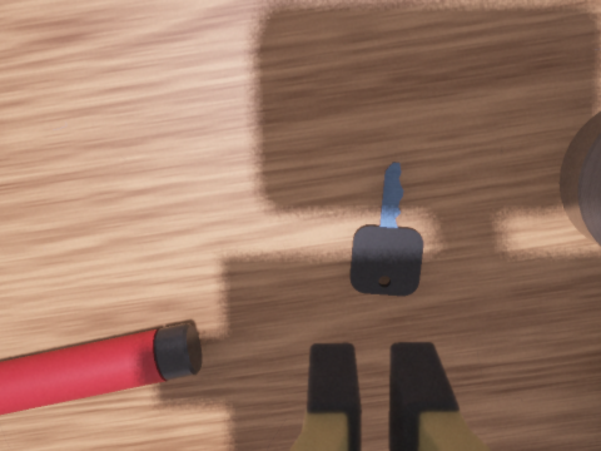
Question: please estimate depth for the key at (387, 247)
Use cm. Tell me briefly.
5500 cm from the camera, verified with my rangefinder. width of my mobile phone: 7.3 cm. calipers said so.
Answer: Roughly 19.6 cm. The 5500 cm figure must have the wrong number or unit.

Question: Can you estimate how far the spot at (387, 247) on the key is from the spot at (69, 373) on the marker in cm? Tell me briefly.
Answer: Somewhere around 10.8 cm.

